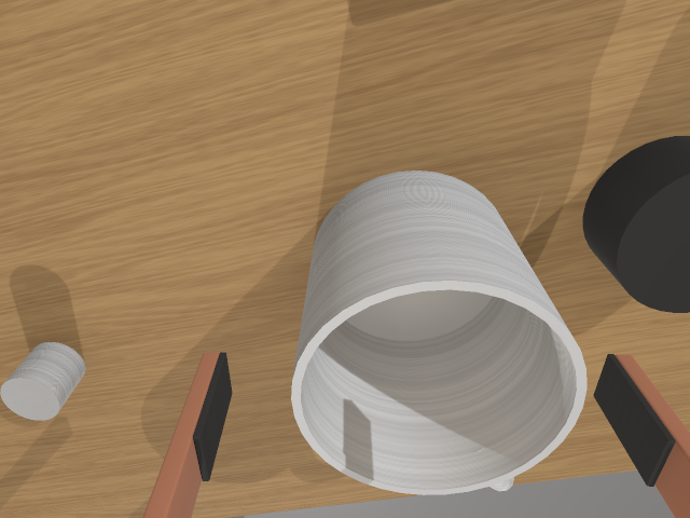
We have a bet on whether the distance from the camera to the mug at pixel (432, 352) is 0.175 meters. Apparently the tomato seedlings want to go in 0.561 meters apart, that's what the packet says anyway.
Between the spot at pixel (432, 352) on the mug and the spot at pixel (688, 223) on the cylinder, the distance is 0.113 meters.
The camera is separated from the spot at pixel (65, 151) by 0.206 meters.
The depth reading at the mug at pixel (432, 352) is 0.236 meters.
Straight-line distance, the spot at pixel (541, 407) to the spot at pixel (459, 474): 0.038 meters.
